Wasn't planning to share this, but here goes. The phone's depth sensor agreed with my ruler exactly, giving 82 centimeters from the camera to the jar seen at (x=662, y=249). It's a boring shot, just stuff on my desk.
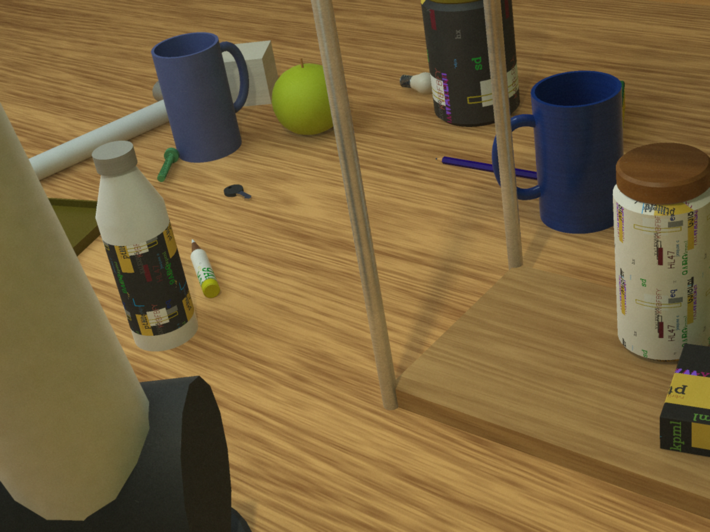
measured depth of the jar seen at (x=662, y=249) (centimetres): 82
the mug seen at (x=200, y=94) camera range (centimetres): 133.4
